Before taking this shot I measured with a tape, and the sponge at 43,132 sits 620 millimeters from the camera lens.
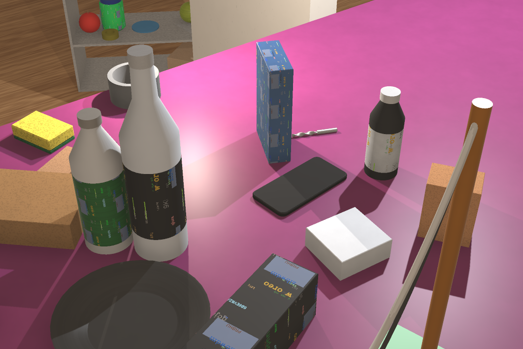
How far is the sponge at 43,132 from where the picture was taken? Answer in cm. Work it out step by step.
Depth = 62.0 cm, as given
Answer: 62.0 cm
